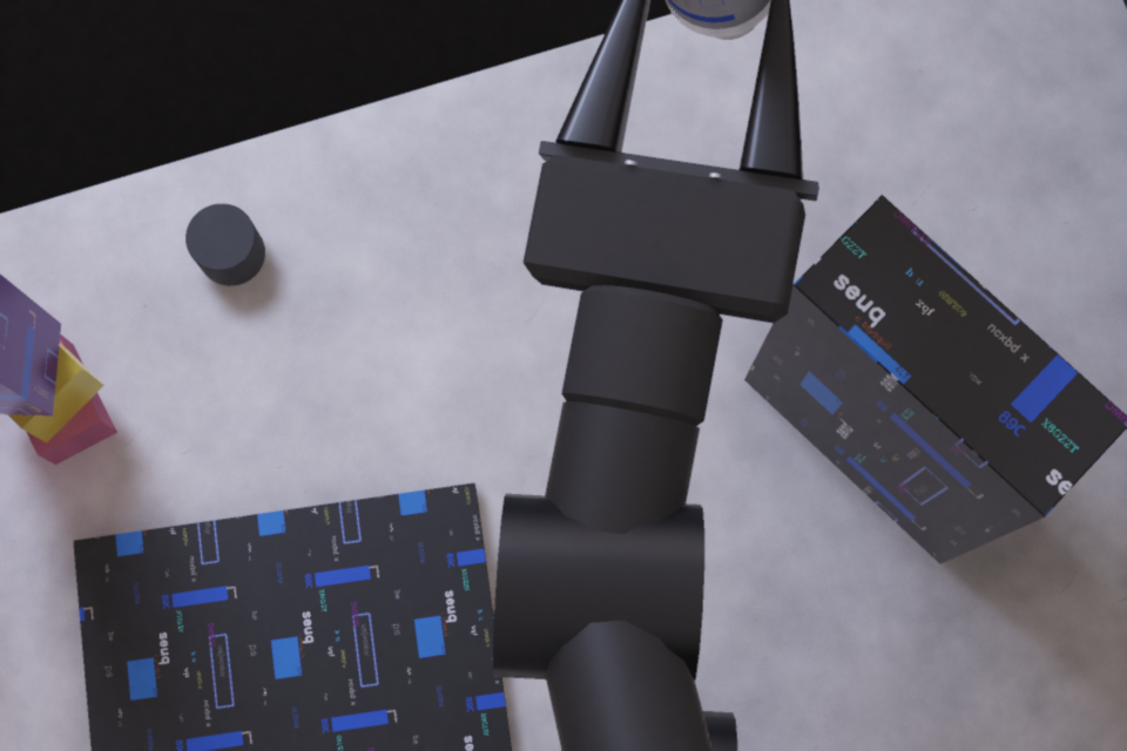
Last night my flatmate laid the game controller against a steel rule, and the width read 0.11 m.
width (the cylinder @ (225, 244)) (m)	0.04
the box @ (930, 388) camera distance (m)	0.75
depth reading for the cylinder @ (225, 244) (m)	0.95
